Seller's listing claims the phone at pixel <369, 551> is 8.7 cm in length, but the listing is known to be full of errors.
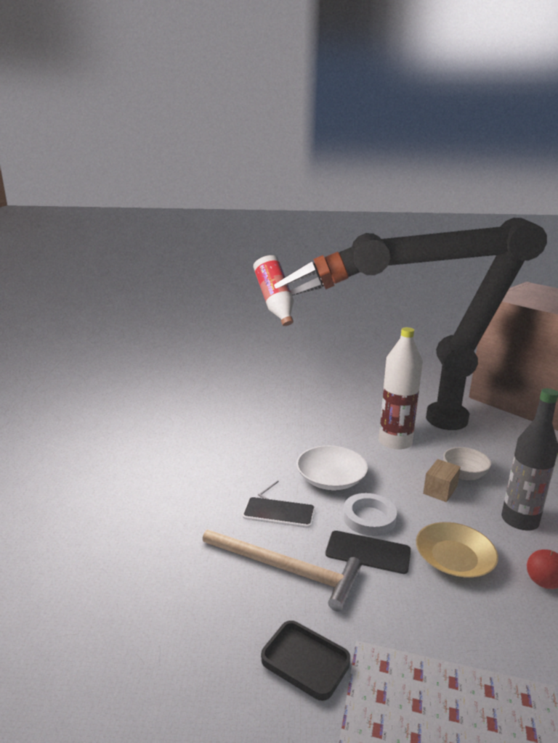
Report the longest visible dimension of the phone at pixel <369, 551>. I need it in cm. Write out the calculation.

Distance ≈ 107.4 cm
Edge pixels: (327, 543), (409, 560)
Apparent size = √((409 − 327)² + (560 − 543)²) = 84 px
Focal length ≈ 560 px
Real size = distance × apparent size ÷ focal length = 107.4 × 84 ÷ 560 = 16.1 cm
